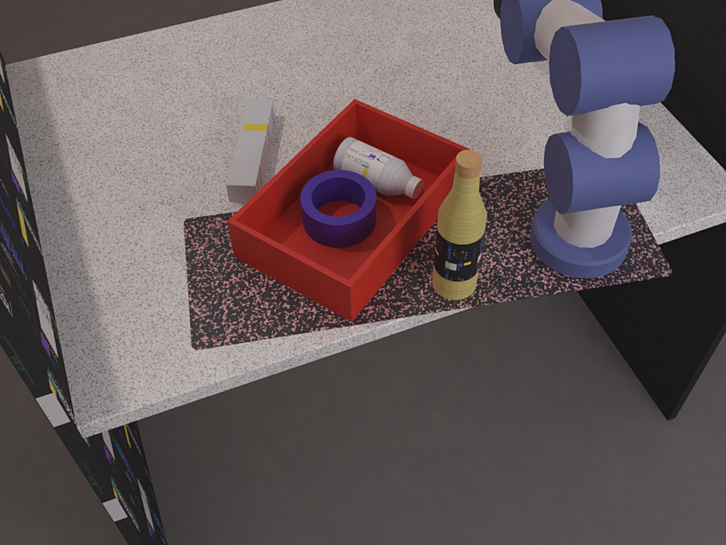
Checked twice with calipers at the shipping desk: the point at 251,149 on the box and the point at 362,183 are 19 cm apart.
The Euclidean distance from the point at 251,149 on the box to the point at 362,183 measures 19 cm.
